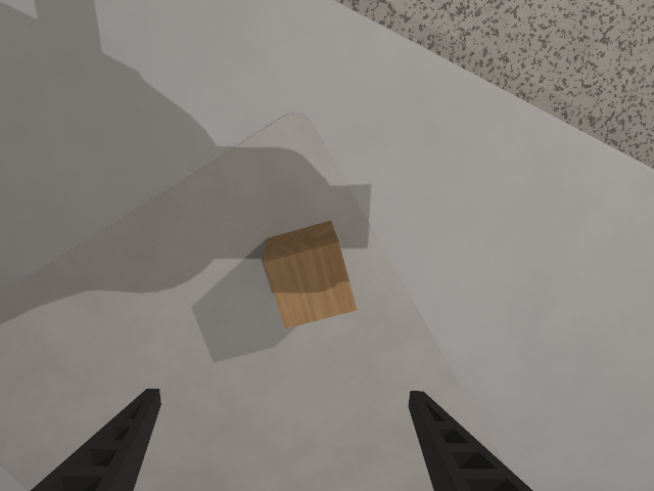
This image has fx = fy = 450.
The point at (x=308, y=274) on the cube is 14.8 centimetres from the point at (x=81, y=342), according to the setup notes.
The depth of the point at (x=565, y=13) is 76.4 centimetres.
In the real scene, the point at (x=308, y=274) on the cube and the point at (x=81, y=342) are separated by 14.8 centimetres, point to point.
